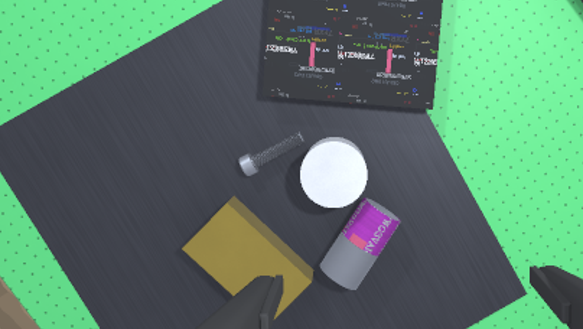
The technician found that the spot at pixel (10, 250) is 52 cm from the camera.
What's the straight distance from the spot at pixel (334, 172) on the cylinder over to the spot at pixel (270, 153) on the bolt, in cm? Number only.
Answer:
5.9
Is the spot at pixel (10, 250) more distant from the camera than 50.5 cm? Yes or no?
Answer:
yes
